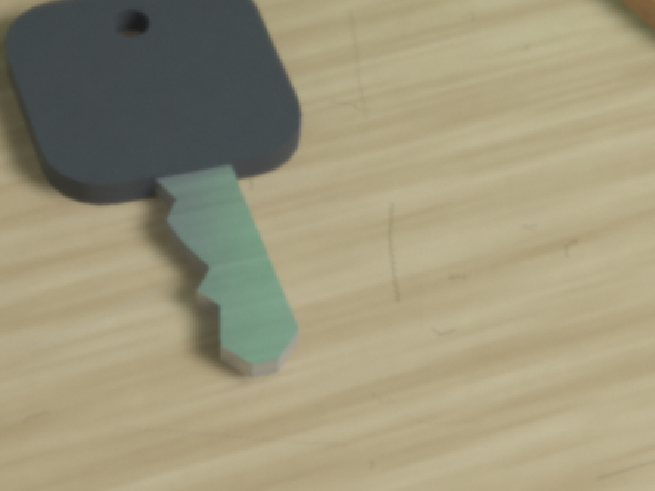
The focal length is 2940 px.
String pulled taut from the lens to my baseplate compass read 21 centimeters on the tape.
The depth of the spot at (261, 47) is 30.1 centimeters.
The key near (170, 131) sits 29.3 centimeters from the camera.
